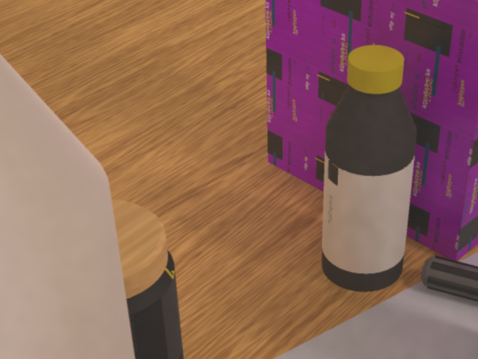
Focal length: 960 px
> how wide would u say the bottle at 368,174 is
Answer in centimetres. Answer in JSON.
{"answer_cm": 5}
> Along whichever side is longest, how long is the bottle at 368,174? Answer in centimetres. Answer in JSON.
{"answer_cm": 15.1}
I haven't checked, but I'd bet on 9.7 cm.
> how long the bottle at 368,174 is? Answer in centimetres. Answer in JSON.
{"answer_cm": 15.1}
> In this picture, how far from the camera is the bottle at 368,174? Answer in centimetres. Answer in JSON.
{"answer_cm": 53.8}
